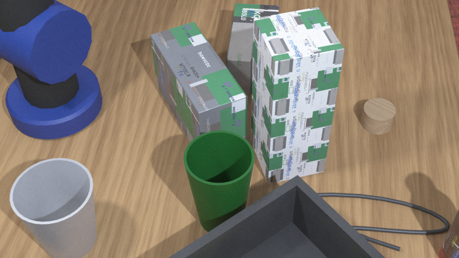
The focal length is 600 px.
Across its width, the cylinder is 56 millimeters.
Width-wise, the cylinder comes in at 56 millimeters.
